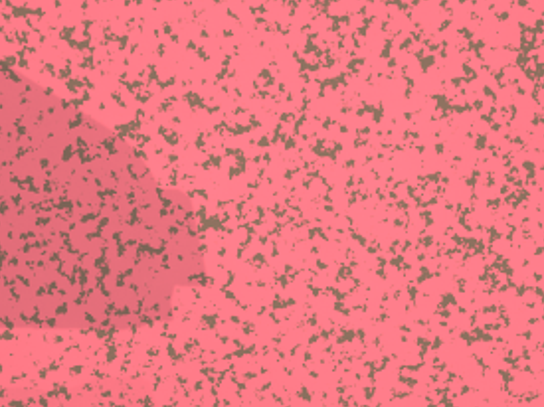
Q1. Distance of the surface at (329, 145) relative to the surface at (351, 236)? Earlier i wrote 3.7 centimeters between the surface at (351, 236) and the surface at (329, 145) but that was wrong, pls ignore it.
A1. I get 2.8 centimeters.

